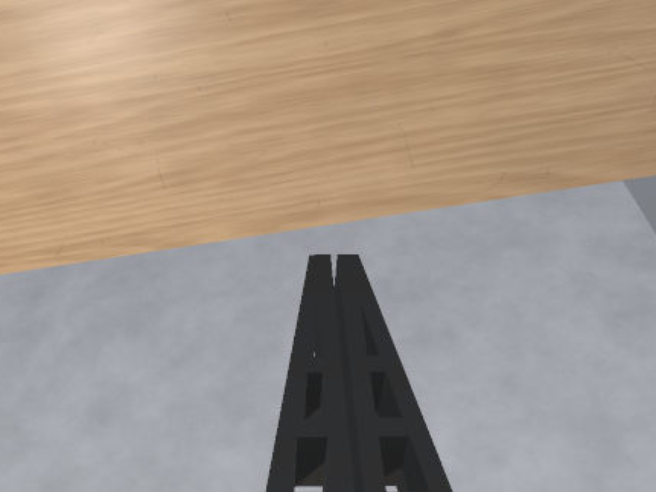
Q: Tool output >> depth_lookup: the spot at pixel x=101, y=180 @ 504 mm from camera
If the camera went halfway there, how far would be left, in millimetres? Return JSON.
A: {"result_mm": 252}
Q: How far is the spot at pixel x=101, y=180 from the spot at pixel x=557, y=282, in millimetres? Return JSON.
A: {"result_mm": 494}
